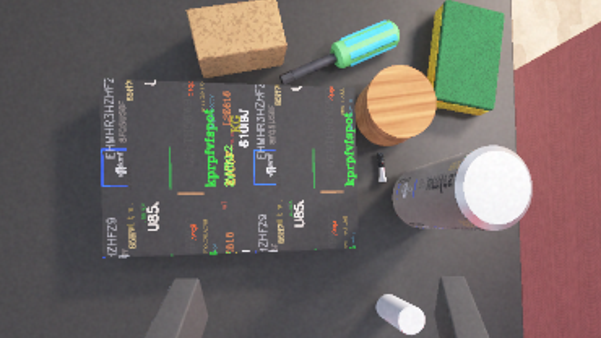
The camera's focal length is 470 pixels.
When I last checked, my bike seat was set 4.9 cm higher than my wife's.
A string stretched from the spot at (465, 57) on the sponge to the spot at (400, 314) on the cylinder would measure 22.4 cm.
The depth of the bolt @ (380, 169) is 40 cm.
